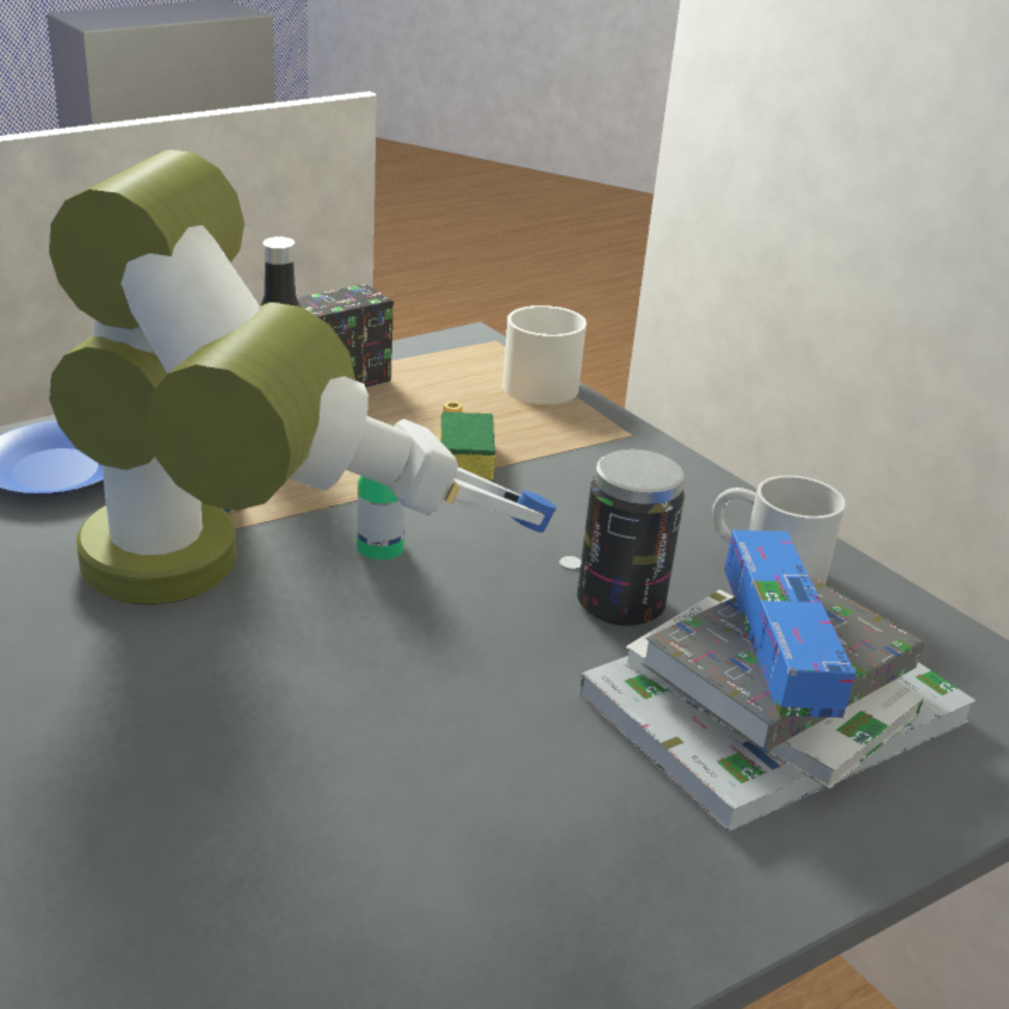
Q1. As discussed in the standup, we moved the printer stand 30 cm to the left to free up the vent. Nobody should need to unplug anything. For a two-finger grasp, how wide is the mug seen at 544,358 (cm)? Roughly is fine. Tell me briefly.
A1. I'd estimate 9 cm.

